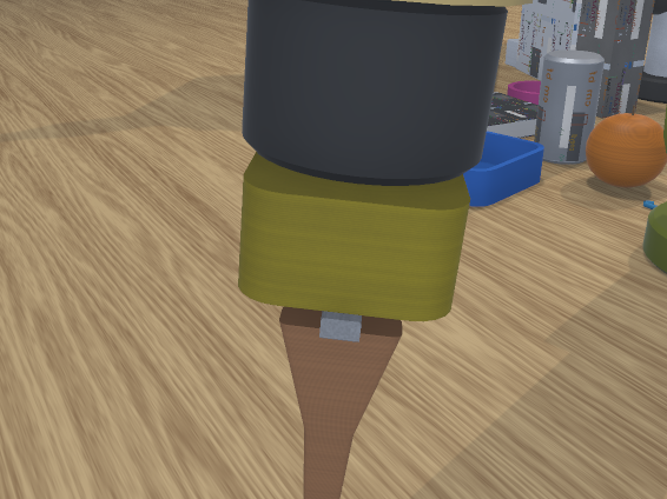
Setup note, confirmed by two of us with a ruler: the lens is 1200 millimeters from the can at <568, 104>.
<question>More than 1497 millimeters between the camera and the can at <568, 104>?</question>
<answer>no</answer>
